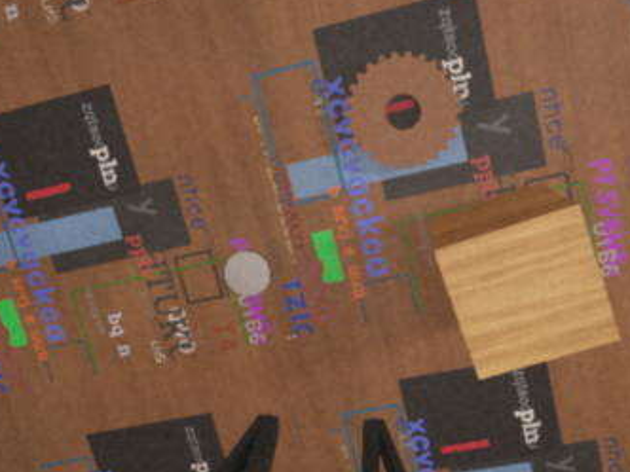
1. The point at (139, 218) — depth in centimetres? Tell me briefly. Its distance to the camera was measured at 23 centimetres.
23cm, going by the figure you gave.
